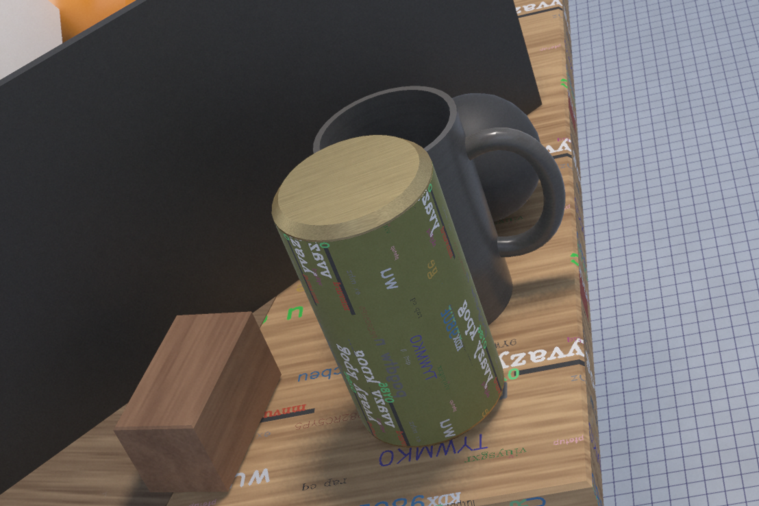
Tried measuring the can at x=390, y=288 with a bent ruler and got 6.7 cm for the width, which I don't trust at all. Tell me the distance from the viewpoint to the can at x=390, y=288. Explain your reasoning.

True size ≈ 6.4 cm
Edges: (317, 318), (467, 266)
Size in the image = sqrt((467 - 317)^2 + (318 - 266)^2) = 159 px
Focal length ≈ 1410 px
Depth = focal length * true size / size in the image = 1410 * 6.4 / 159 = 56.8 cm
